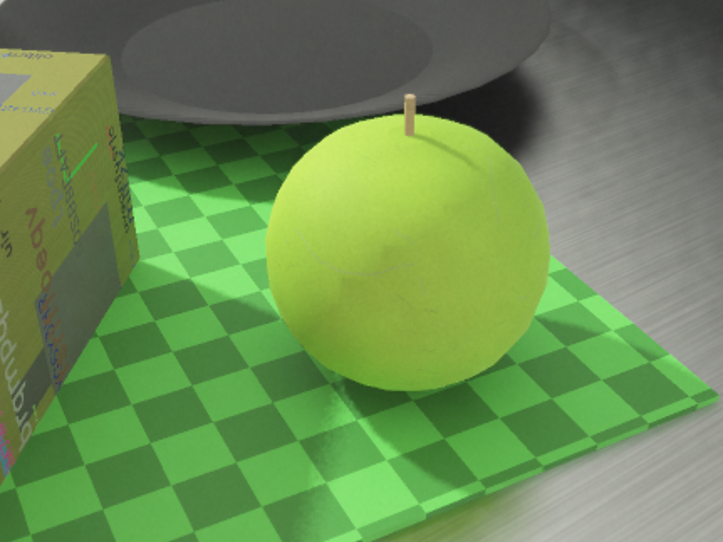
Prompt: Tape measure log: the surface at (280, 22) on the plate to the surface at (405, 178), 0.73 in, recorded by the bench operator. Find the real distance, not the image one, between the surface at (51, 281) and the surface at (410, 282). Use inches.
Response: 3.8 in.

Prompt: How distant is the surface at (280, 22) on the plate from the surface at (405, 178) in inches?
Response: Roughly 11 in. The 0.73 in figure must have the wrong number or unit.

